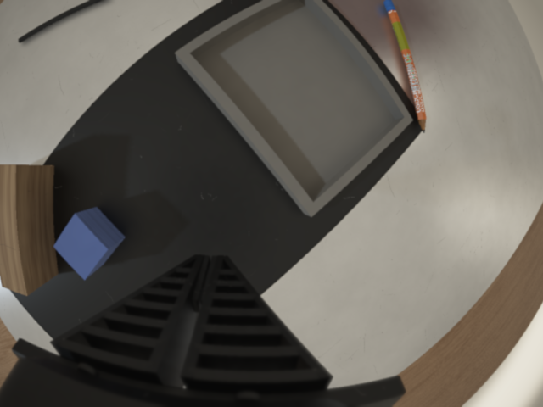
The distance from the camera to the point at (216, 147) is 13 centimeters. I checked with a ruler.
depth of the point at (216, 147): 13 centimeters
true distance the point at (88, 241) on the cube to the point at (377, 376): 25 centimeters
